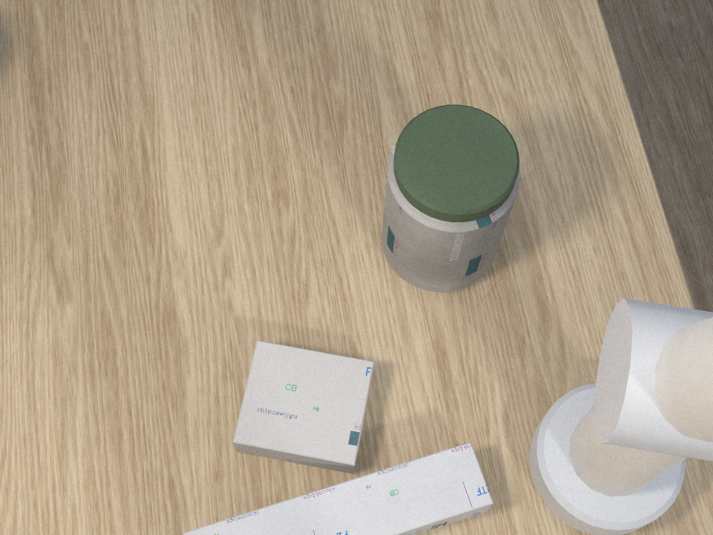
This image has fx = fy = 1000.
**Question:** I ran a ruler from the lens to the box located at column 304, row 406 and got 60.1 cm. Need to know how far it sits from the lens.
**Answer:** The depth is 60.1 cm.

